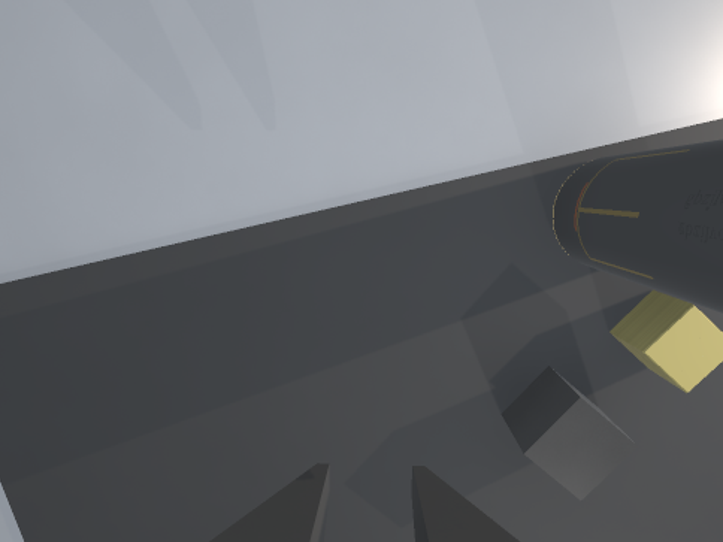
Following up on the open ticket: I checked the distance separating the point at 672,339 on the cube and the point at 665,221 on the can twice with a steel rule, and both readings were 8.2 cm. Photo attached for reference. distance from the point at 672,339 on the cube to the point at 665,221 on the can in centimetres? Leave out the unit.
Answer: 8.2
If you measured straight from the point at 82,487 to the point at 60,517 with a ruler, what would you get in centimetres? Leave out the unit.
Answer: 2.1
